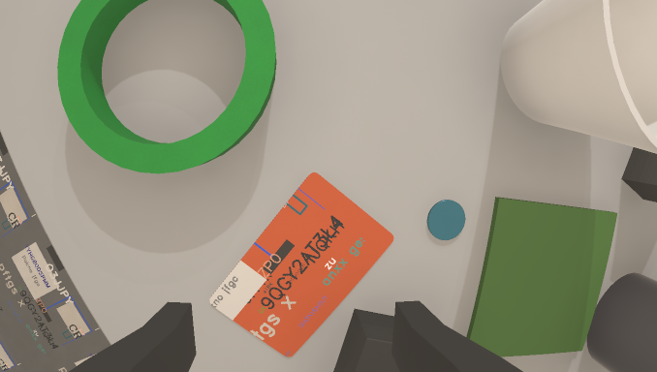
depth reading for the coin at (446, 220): 20.9 cm.
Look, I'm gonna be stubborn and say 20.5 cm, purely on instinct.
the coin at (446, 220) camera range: 20.9 cm.
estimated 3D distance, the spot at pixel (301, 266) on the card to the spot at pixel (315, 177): 4.5 cm.
